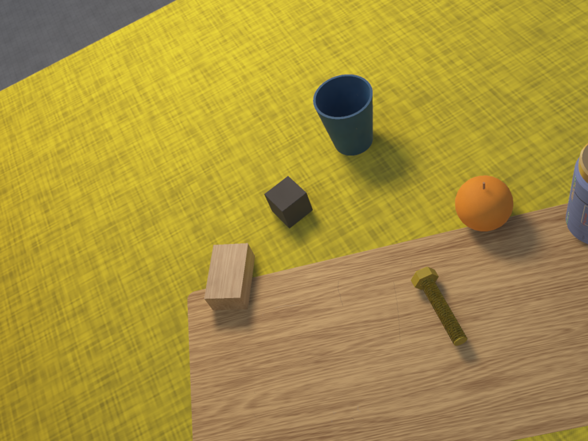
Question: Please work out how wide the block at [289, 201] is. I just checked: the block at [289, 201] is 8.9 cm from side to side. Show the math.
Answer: True size ~ 8.9 cm (your figure)
So the width is 8.9 cm.
